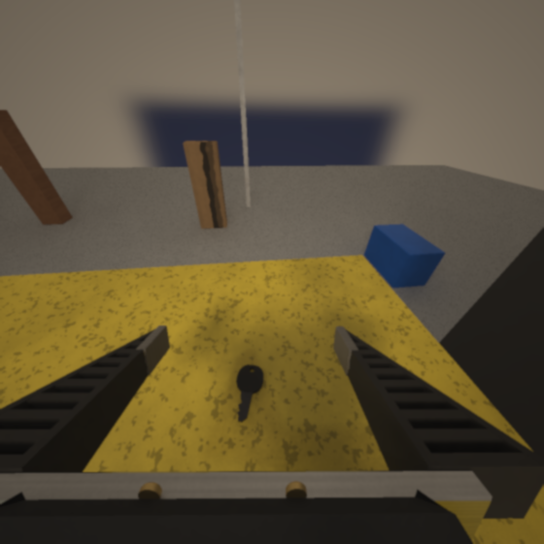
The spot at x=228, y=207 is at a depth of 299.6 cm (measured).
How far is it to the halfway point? That comes to 149.8 cm.
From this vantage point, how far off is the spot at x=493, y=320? Depth: 55.7 cm.
